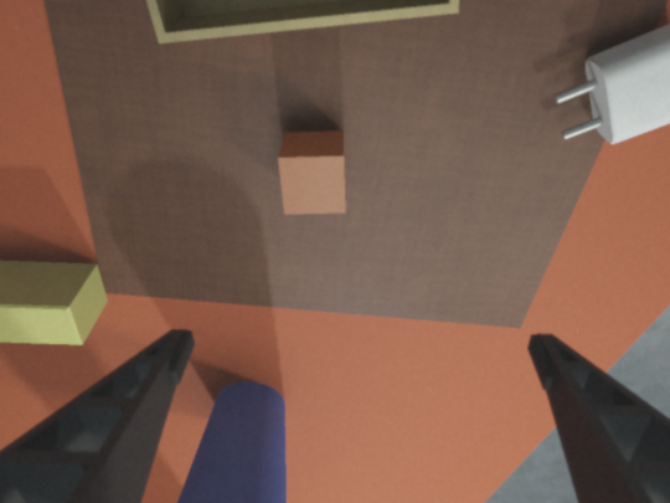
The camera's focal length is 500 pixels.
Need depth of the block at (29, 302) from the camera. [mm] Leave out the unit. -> 266
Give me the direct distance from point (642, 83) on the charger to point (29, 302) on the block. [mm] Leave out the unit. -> 312
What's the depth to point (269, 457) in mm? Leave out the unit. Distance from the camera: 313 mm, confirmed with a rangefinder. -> 313
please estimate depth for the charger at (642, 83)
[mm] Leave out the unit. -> 209
